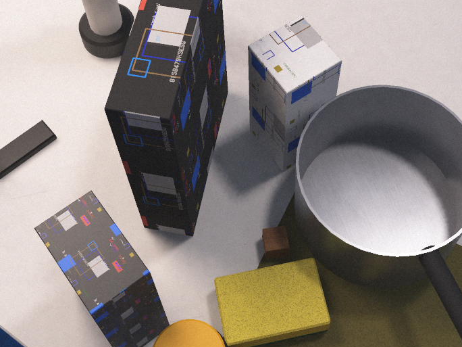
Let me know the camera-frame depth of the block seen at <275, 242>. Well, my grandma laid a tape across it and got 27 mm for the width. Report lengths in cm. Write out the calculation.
Actual size: about 2.7 cm (as stated)
Edges: (263, 244), (288, 240)
Size in the image = sqrt((288 - 263)^2 + (244 - 240)^2) = 25 px
Focal length: about 780 px
Distance = focal length * actual size / size in the image = 780 * 2.7 / 25 = 84.2 cm
